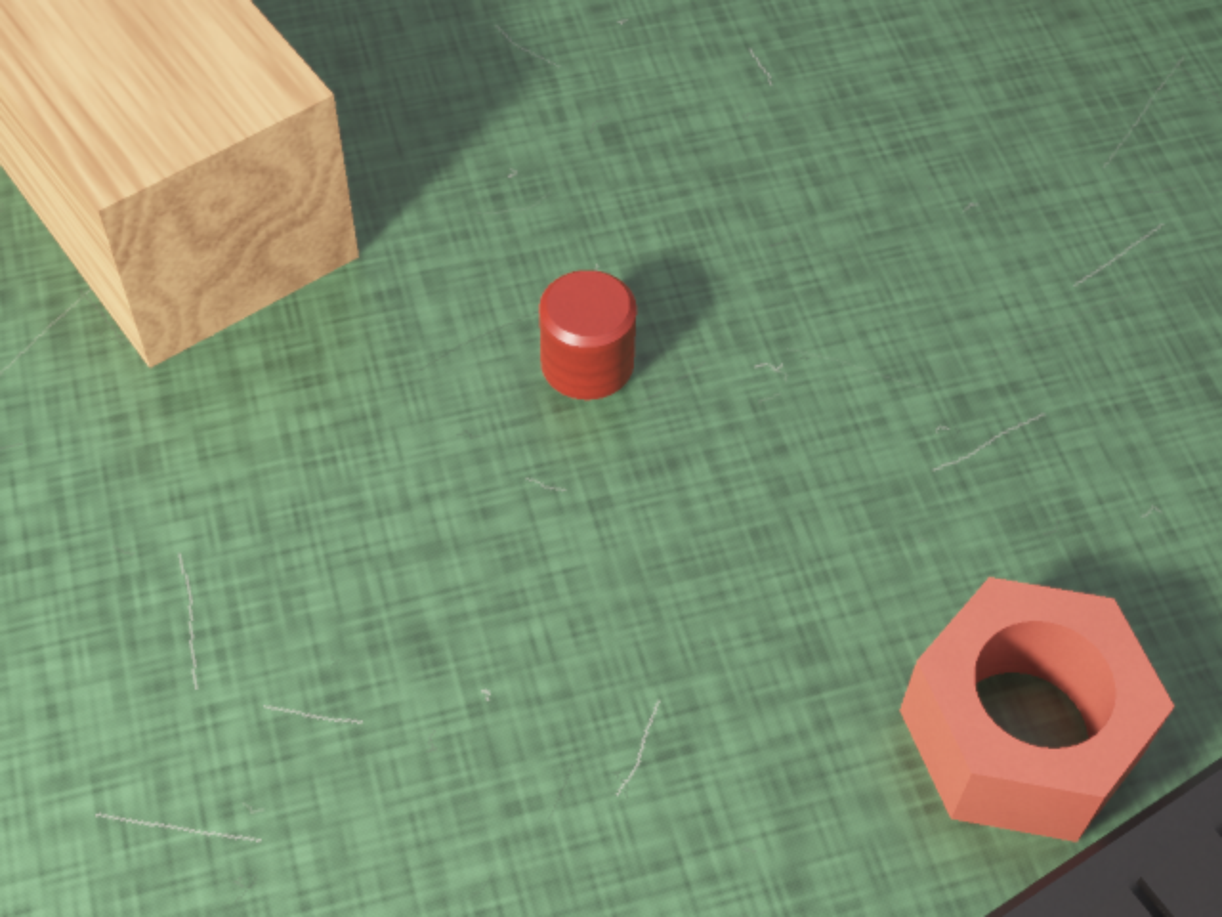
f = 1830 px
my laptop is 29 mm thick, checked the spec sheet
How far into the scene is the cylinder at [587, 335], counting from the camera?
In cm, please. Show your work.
Actual size ≈ 1.8 cm
Opposite edges: (541, 334), (634, 334)
Apparent size = 634 - 541 = 93 px
Distance = focal length × actual size / apparent size = 1830 × 1.8 / 93 = 35.4 cm
